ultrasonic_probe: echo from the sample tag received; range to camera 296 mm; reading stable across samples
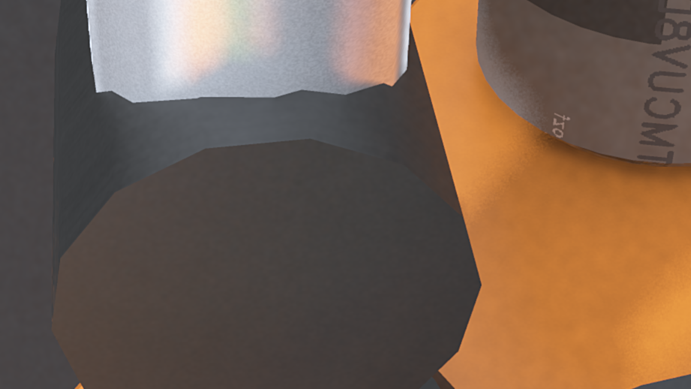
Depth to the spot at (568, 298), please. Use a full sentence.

The range from the camera to the spot at (568, 298) is 341 mm.

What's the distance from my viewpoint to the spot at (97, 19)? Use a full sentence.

The spot at (97, 19) has a depth from the camera of 199 mm.

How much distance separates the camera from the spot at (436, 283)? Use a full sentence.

The distance between the lens and the spot at (436, 283) is 205 mm.

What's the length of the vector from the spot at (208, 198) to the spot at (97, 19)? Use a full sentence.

As the crow flies, the spot at (208, 198) to the spot at (97, 19) is 27 mm.

